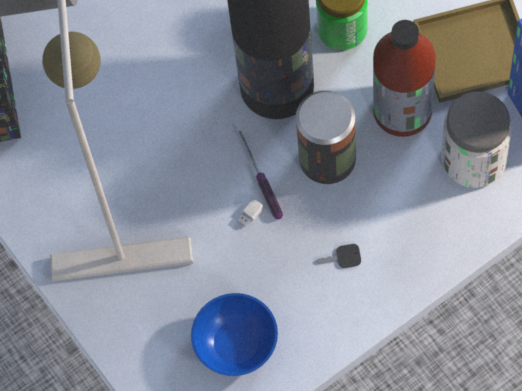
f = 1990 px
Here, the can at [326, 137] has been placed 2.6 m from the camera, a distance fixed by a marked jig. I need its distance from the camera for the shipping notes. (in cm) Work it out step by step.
Distance ≈ 260.0 cm (your figure)
There's nothing to calculate: the depth is 260.0 cm.
